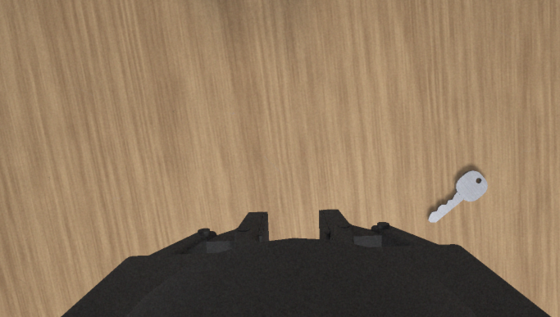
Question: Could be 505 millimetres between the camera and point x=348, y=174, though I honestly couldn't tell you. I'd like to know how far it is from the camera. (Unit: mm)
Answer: 248 millimetres.

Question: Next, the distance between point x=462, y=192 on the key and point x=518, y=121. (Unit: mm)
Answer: 62 millimetres.

